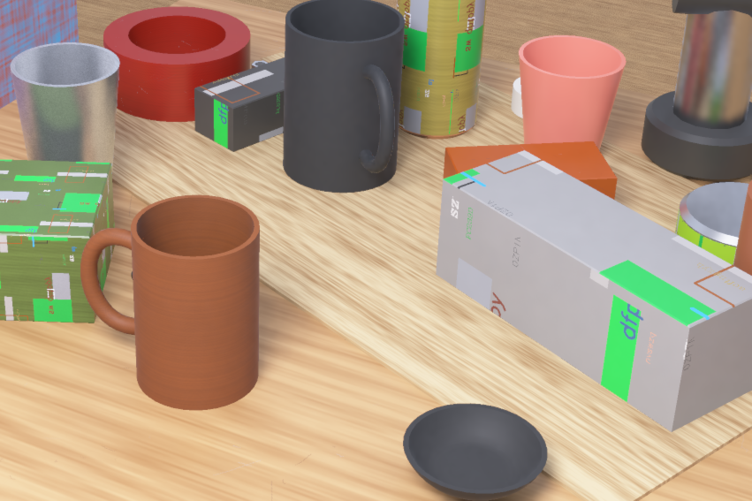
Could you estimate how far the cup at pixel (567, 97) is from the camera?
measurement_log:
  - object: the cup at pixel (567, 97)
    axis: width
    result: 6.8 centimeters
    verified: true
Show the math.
Physical size ~ 6.8 cm (from the question)
Opposite edges: (520, 87), (615, 95)
Size in the image = sqrt((615 - 520)**2 + (95 - 87)**2) = 95 px
Focal length ~ 1550 px
Depth = focal length * physical size / size in the image = 1550 * 6.8 / 95 = 110.9 cm
